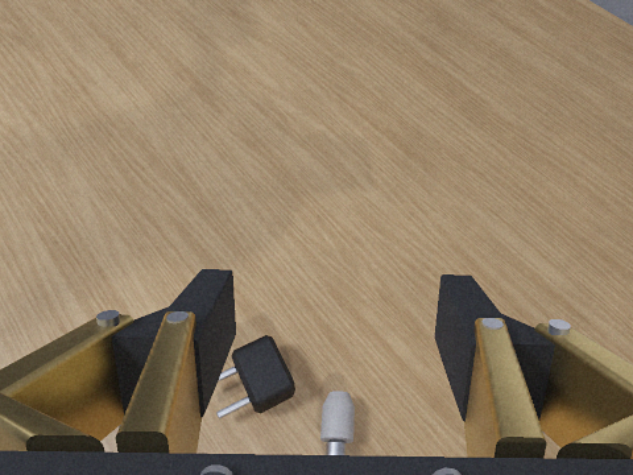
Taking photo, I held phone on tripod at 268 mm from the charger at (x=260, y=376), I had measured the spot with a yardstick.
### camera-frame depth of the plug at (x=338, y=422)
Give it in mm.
~262 mm.

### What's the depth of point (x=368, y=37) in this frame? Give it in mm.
~469 mm.

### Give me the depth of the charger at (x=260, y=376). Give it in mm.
268 mm.

